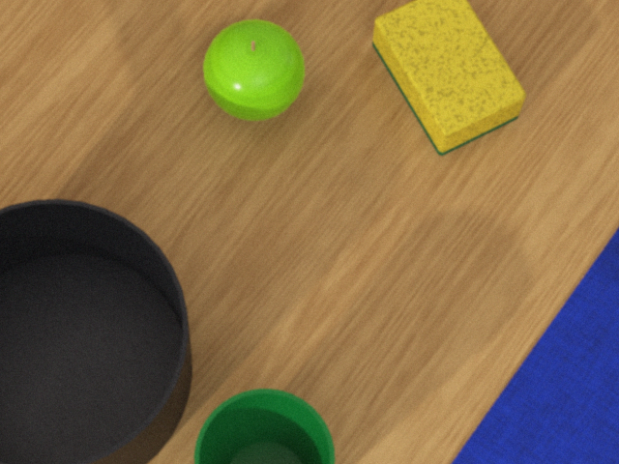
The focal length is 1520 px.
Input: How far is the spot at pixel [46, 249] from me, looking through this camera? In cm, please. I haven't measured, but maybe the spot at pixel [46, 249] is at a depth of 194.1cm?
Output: Around 101.2cm.
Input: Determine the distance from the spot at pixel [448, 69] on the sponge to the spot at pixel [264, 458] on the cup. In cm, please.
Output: Around 29.1cm.
